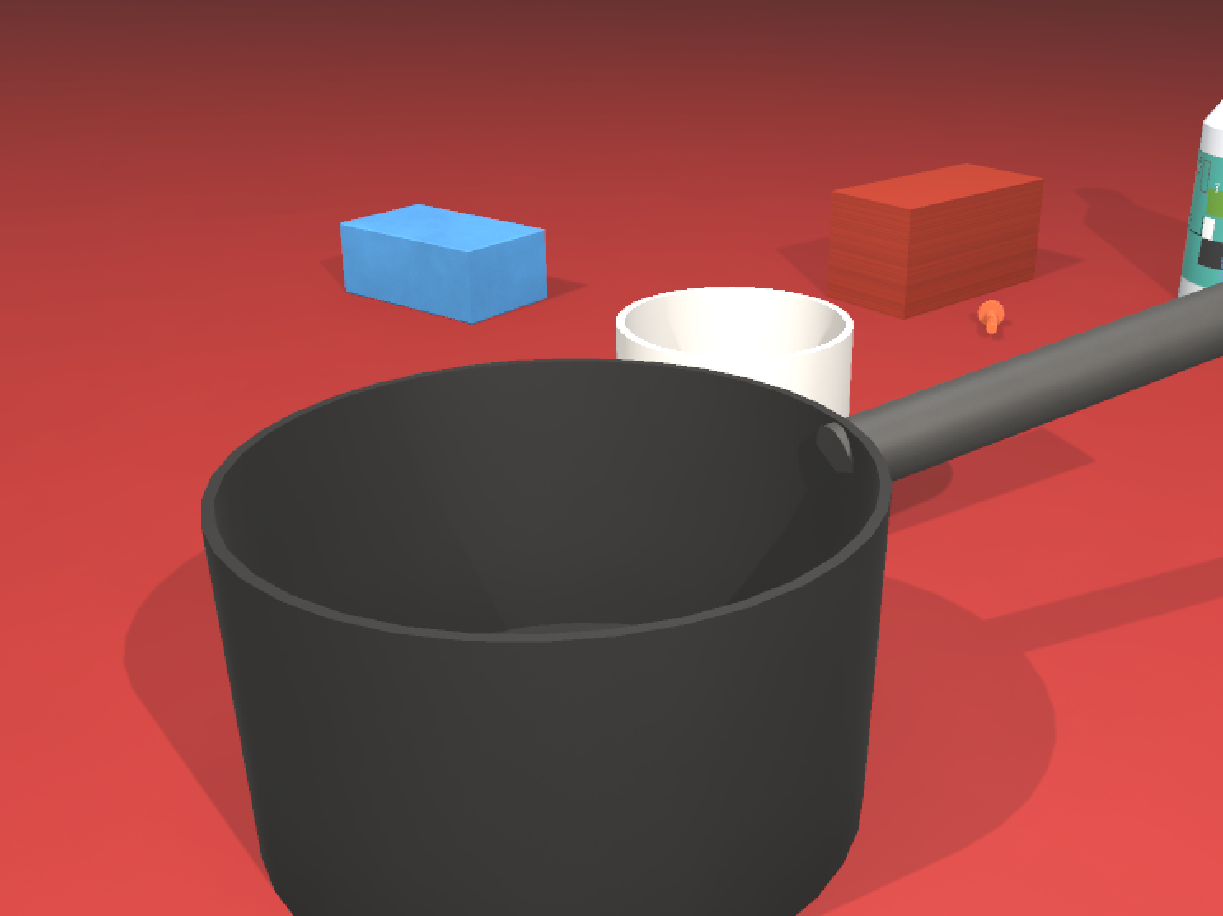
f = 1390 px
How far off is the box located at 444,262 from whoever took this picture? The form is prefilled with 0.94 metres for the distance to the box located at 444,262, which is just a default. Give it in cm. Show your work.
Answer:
True span ~ 12.0 cm
Edge pixels: (341, 243), (546, 284)
Span in pixels = sqrt((546 - 341)**2 + (284 - 243)**2) = 209 px
Depth = focal length * true span / span in pixels = 1390 * 12.0 / 209 = 79.8 cm
